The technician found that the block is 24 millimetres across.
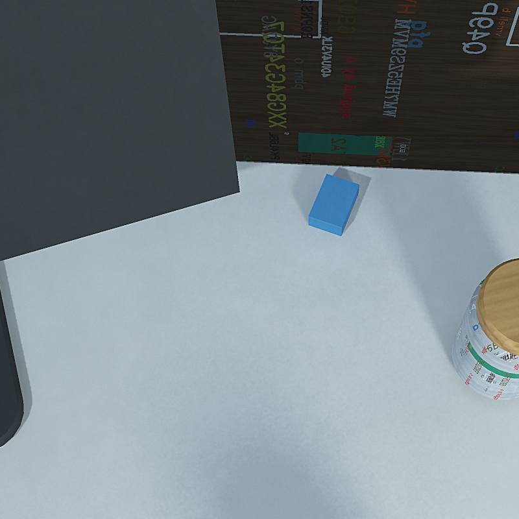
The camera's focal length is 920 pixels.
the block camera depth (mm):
595
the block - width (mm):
24
